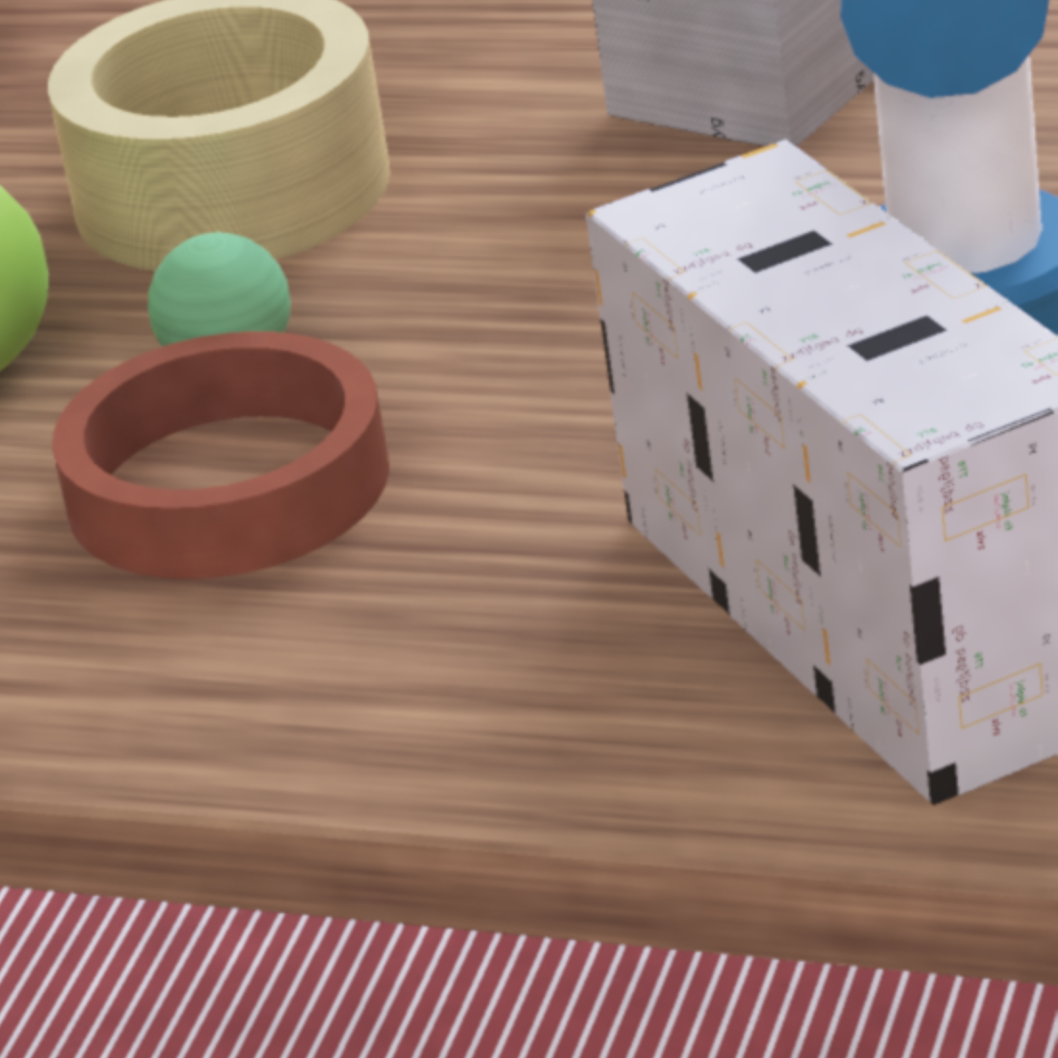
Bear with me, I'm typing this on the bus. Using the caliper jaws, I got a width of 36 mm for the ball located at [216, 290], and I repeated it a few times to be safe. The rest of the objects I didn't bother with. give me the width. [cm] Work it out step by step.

True span = 3.6 cm (your figure)
Answer: 3.6 cm
